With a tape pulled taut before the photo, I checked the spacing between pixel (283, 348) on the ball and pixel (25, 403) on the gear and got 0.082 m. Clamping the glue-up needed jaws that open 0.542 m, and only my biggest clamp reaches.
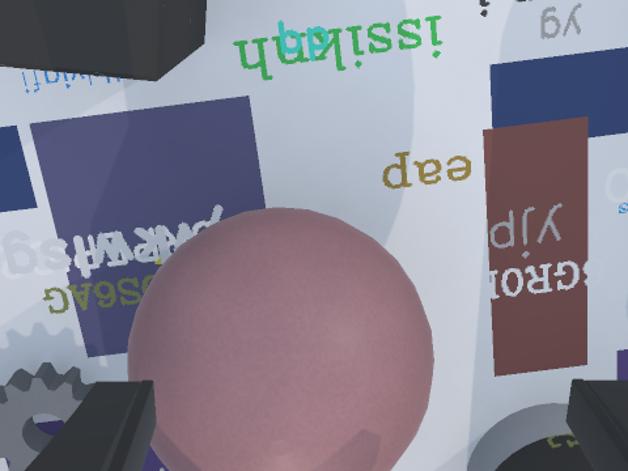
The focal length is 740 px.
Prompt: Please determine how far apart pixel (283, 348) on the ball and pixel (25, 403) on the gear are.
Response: 0.082 m

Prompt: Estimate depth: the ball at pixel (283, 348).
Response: ~0.112 m

